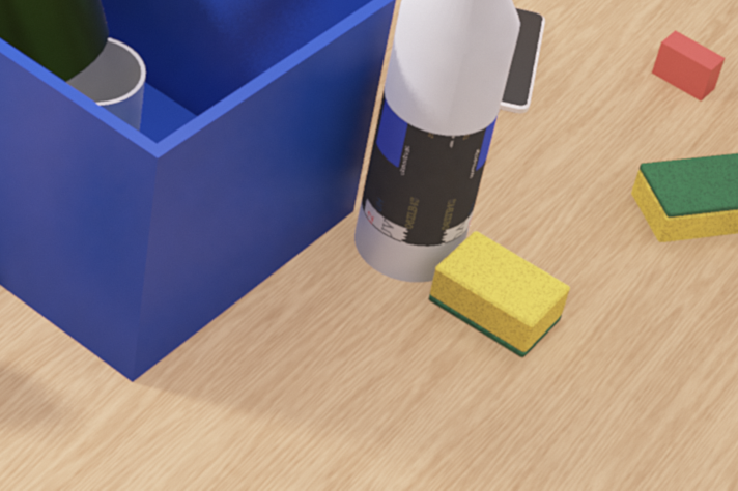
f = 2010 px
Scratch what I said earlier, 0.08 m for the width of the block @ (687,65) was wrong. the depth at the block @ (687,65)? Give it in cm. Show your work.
Real size ≈ 5.9 cm
Endpoints: (659, 49), (717, 82)
Apparent size = √((717 − 659)² + (82 − 49)²) = 67 px
Depth = focal length × real size ÷ apparent size = 2010 × 5.9 ÷ 67 = 177.0 cm
